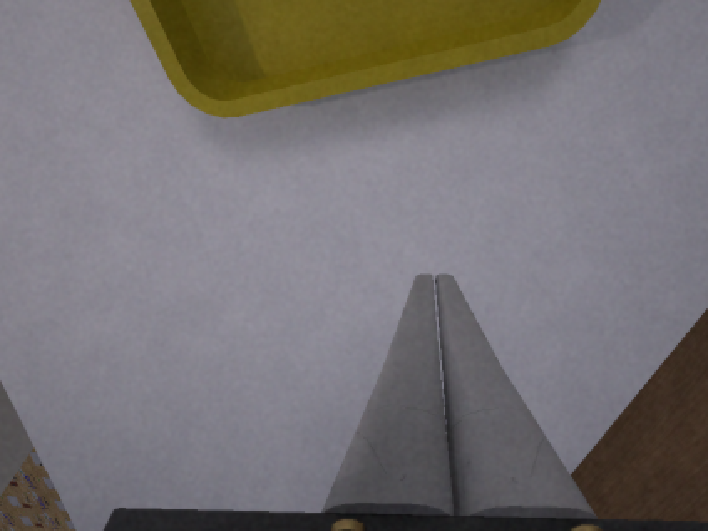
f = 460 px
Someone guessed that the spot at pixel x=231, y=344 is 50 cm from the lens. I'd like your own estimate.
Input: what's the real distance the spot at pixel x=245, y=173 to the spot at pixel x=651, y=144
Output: approximately 23.1 cm
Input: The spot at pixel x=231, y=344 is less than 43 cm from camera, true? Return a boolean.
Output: true
